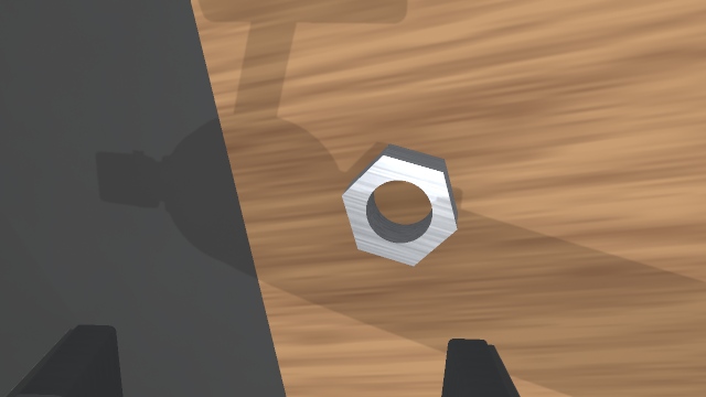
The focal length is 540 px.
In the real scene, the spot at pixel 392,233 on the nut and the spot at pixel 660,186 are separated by 10 centimeters, point to point.
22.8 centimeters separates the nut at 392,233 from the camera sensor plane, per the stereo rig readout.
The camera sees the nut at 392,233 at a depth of 22.8 centimeters.
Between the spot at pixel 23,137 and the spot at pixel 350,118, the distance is 16.2 centimeters.
